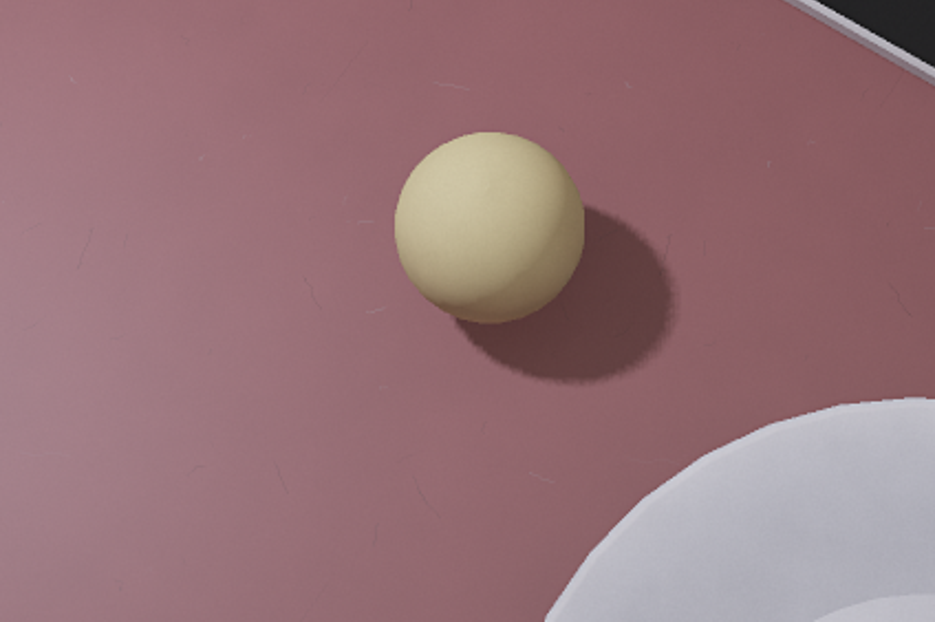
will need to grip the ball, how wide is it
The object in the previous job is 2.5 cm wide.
Measured across, the ball comes to 5.4 cm.
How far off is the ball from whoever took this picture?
The camera is separated from the ball by 61.2 cm.
